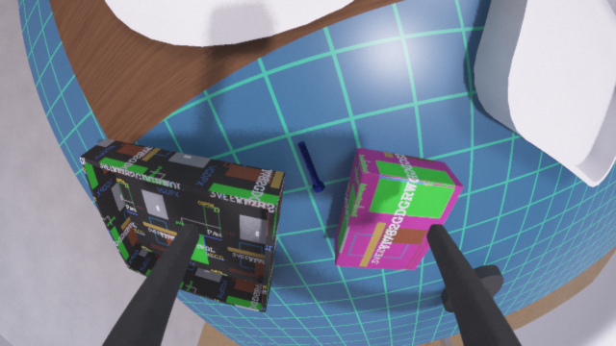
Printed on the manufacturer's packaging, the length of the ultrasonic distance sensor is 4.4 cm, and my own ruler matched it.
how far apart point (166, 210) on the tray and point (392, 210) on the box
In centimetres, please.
Roughly 19.8 cm.
